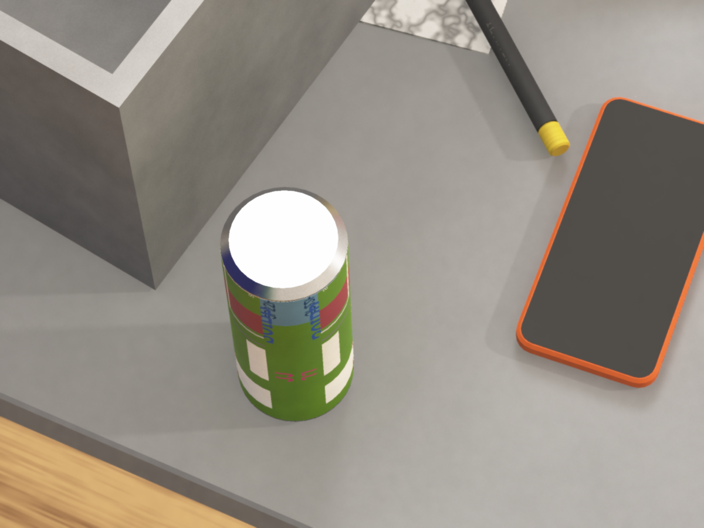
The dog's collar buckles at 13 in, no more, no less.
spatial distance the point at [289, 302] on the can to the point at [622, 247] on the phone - 8.2 in
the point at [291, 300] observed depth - 42 in
